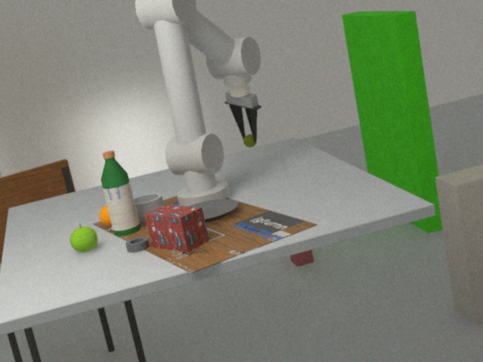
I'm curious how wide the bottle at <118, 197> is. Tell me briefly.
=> 0.2 feet or so.
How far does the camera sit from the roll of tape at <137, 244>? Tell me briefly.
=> Maybe 6.3 feet.
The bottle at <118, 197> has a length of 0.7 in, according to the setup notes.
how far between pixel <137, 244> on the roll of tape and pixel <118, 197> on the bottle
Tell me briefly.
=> Looks like 0.6 feet.
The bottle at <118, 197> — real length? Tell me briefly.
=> About 0.7 feet, going by the photo. Is 0.7 in a typo?
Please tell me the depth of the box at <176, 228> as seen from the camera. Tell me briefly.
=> It's roughly 6.1 feet from the lens.
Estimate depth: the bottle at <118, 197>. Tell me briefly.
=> It's 6.8 feet away.
